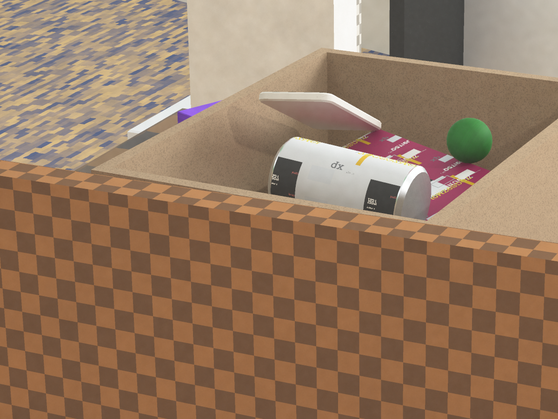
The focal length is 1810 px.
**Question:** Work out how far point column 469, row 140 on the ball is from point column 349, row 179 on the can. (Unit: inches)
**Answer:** 5.9 inches

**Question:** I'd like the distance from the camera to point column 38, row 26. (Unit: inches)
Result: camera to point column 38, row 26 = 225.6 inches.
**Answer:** 225.6 inches

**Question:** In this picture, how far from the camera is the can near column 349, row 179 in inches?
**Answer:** 57.7 inches

